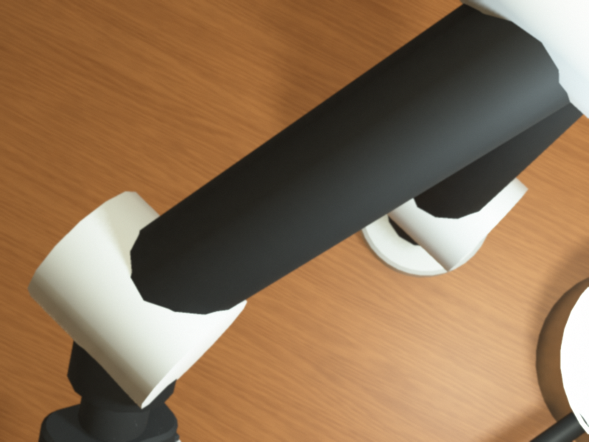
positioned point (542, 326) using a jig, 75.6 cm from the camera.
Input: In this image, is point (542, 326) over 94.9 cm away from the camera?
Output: No.
